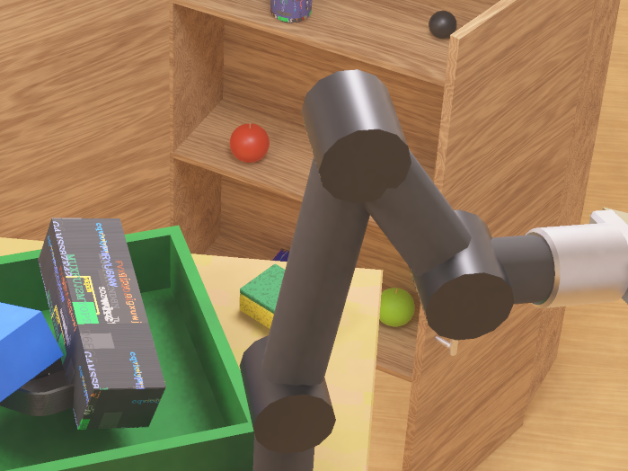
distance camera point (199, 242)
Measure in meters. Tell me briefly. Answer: The camera depth at point (199, 242) is 3.36 metres.
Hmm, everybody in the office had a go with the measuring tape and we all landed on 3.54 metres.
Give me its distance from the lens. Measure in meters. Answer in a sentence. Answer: Relative to the camera, point (199, 242) sits at a depth of 3.54 metres.
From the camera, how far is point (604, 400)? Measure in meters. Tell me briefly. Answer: The camera is separated from point (604, 400) by 3.35 metres.
